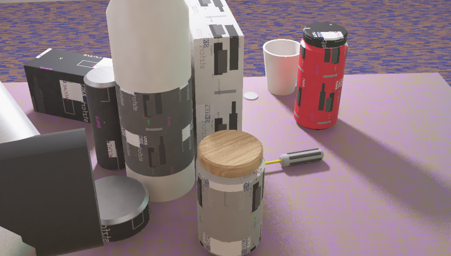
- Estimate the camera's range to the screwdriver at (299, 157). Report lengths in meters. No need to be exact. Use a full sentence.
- The screwdriver at (299, 157) has a depth from the camera of 0.7 meters.
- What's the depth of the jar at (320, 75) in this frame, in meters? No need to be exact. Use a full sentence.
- The distance from the camera to the jar at (320, 75) is 0.73 meters.
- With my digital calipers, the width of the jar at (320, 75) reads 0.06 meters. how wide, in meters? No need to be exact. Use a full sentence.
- The jar at (320, 75) measures 0.06 meters across.
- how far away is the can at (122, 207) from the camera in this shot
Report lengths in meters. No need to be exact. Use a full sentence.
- The range from the camera to the can at (122, 207) is 0.55 meters.
